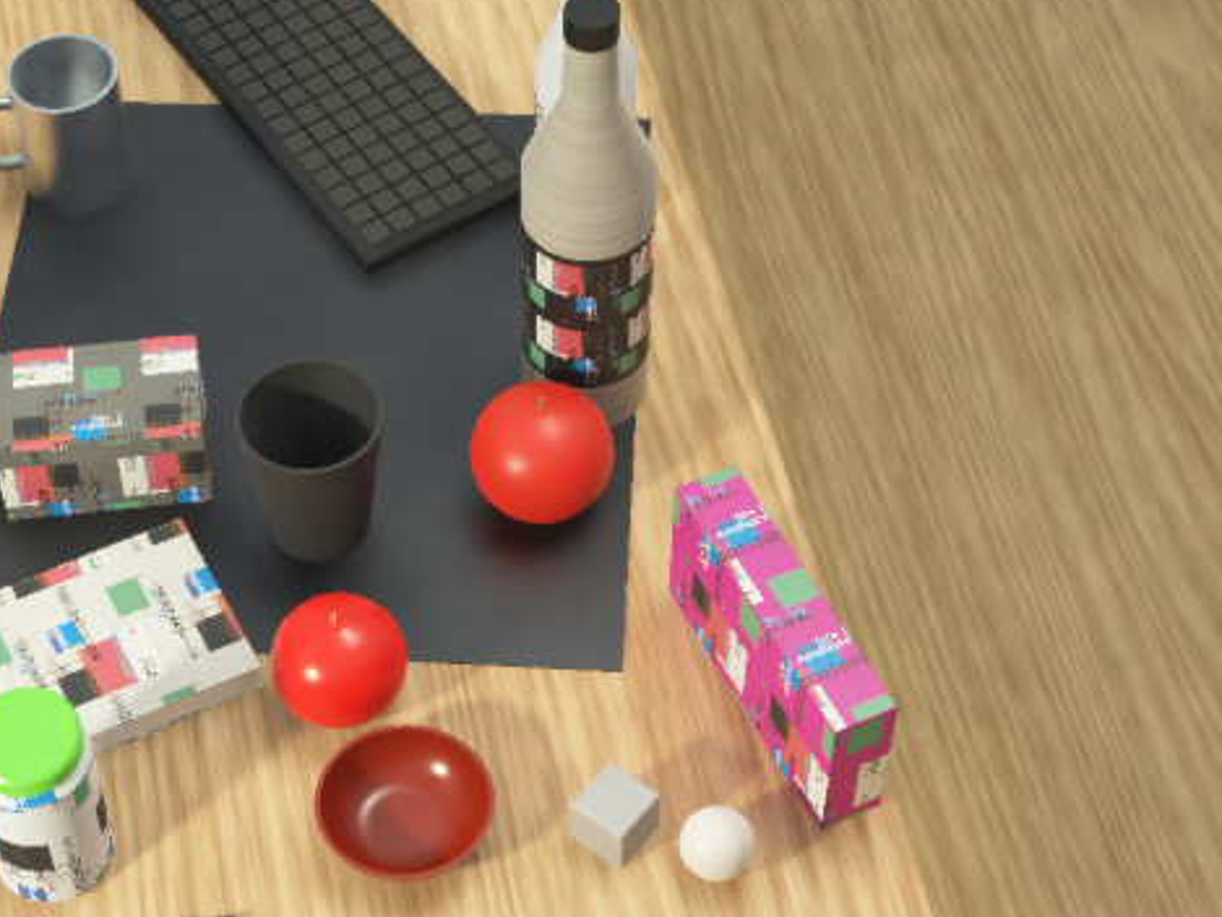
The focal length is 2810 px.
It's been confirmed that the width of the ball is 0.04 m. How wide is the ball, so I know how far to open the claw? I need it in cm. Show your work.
Actual span = 4.0 cm (given)
There's nothing to calculate: the width is 4.0 cm.
